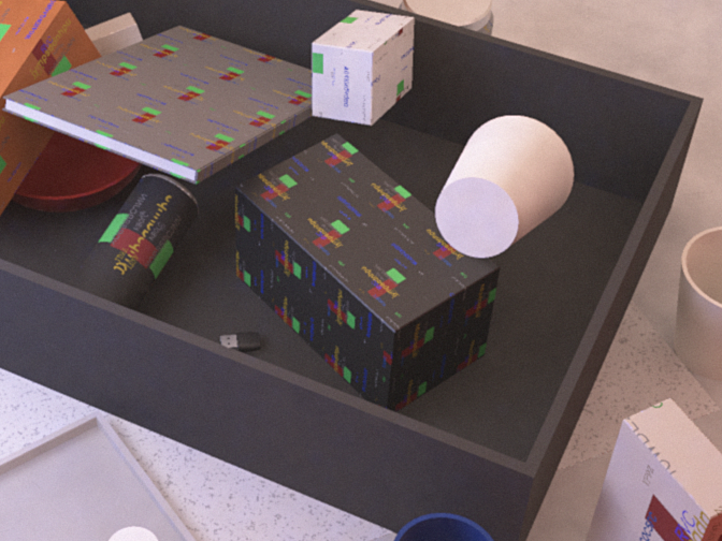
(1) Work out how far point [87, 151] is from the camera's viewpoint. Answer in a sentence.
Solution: It's 120.4 centimeters away.
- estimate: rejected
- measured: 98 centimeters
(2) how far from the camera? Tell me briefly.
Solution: 98 centimeters.
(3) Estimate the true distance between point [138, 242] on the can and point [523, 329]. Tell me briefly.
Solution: 24.8 centimeters
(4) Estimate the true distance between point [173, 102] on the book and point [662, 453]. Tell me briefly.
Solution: Straight line: 37.9 centimeters.
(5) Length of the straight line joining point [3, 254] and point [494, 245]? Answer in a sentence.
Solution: It comes to 32.8 centimeters.
